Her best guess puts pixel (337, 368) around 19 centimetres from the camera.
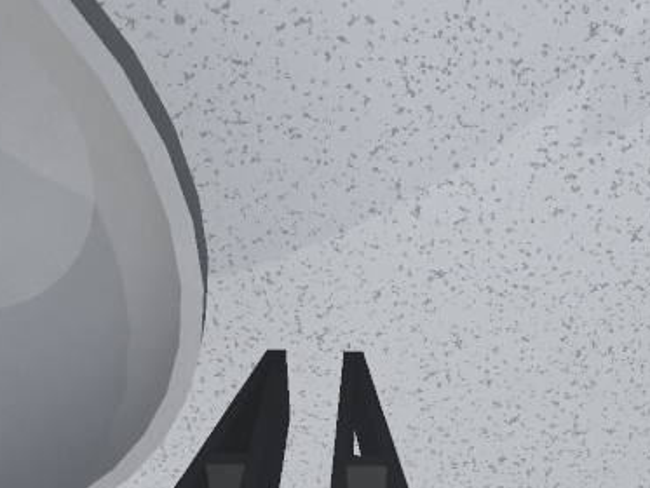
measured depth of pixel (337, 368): 14.8 centimetres
